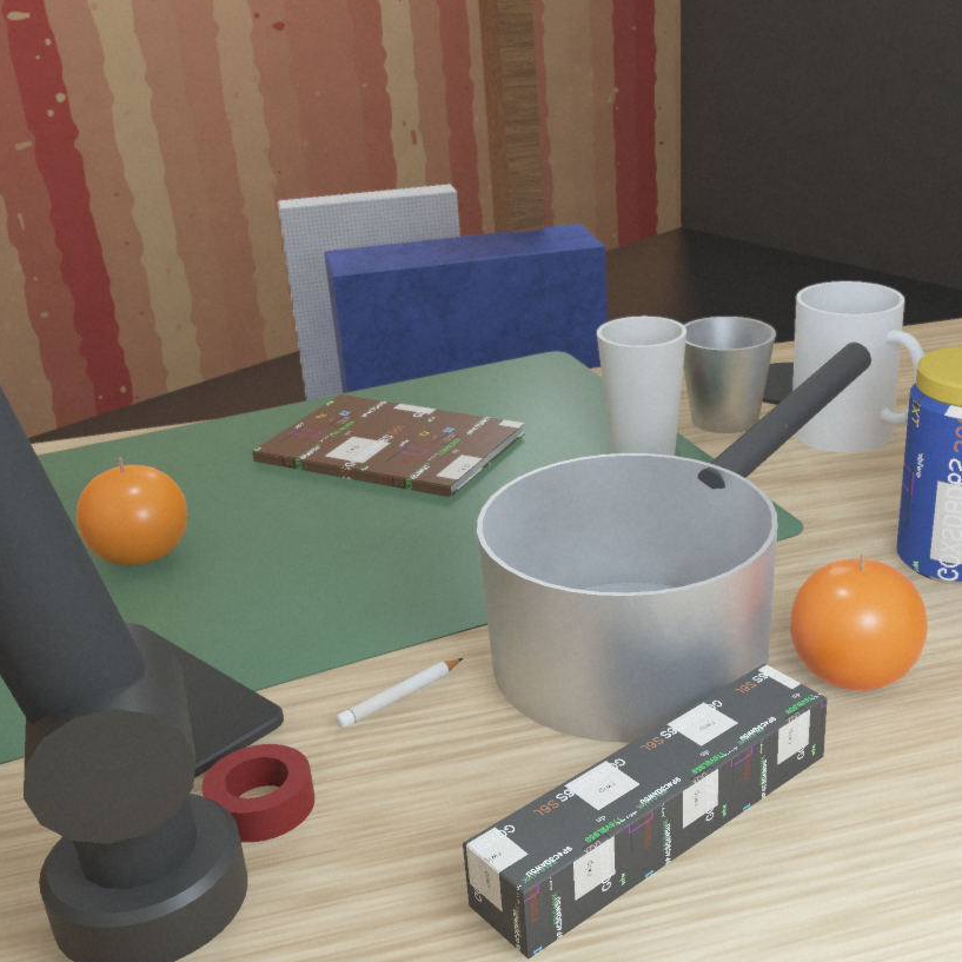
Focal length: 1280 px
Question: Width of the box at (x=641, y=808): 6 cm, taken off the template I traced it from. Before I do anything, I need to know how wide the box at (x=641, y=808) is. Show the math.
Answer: Actual span = 6.0 cm, as given
No estimate is needed, so the answer is 6.0 cm.
